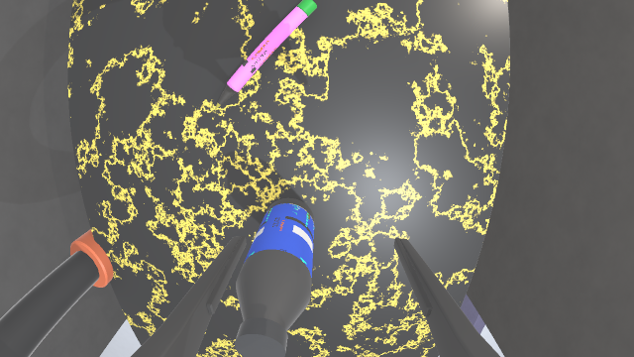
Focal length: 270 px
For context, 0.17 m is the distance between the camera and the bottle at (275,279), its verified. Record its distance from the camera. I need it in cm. 17 cm
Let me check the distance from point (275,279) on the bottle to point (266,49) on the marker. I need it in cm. 20.3 cm
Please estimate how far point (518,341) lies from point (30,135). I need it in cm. 115.3 cm
